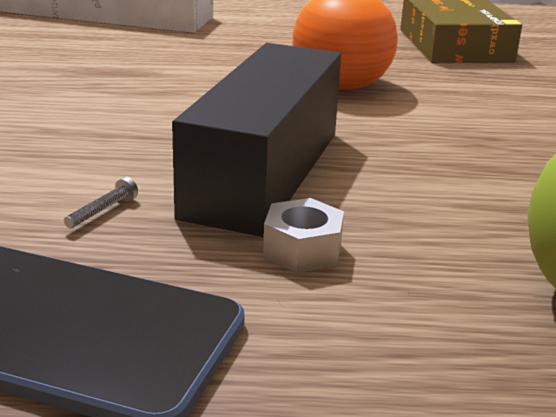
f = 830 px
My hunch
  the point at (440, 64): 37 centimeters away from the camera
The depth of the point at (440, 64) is 60 centimeters.
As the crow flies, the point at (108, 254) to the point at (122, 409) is 11 centimeters.
